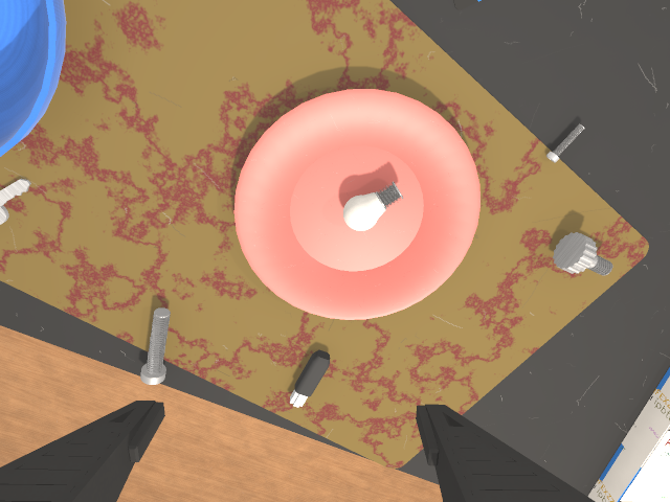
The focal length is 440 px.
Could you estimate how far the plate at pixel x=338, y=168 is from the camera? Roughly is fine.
roughly 29 centimeters

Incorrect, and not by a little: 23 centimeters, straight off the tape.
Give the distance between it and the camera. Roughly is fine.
23 centimeters

